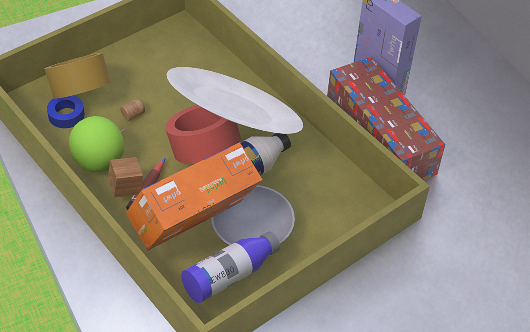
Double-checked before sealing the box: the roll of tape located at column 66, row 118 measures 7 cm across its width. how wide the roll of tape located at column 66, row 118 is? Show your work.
Real size ≈ 7.0 cm (as stated)
There's nothing to calculate: the width is 7.0 cm.
